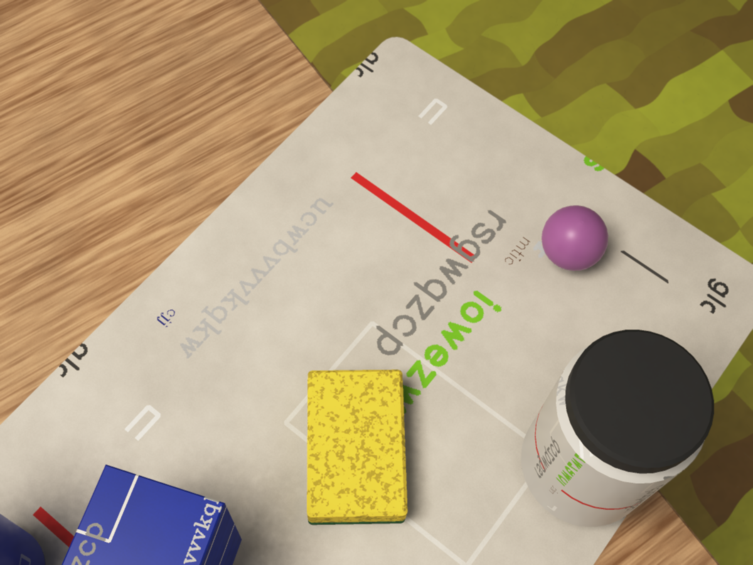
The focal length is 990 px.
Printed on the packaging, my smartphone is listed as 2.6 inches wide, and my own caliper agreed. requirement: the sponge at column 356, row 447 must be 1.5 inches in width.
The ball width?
1.6 inches
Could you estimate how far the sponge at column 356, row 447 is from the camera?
22.8 inches
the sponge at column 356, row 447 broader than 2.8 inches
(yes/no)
no
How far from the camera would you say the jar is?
18.8 inches
